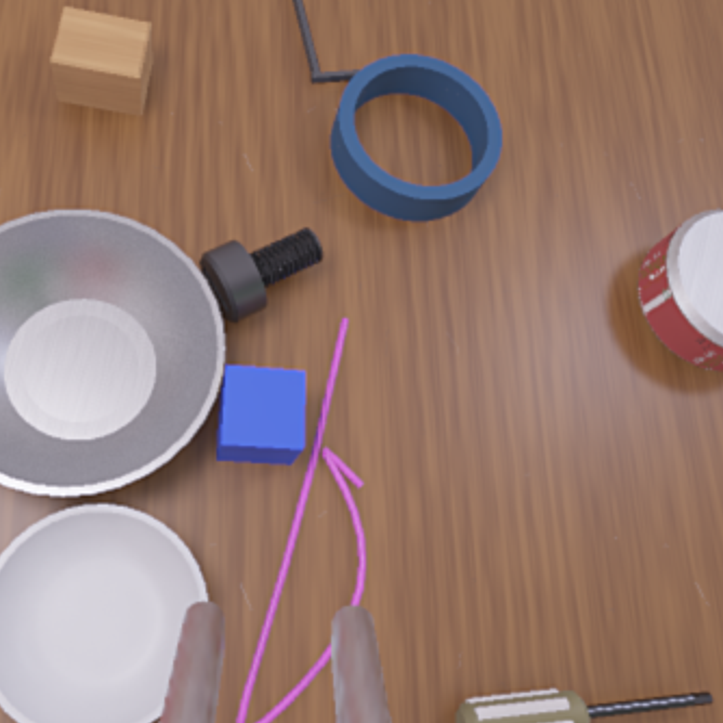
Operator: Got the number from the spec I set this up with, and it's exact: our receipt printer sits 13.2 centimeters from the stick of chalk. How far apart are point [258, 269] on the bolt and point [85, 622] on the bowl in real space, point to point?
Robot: 18 centimeters
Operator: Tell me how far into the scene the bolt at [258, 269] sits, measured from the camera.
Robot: 37.6 centimeters
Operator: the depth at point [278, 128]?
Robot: 43.7 centimeters
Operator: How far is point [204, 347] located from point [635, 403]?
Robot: 23.4 centimeters
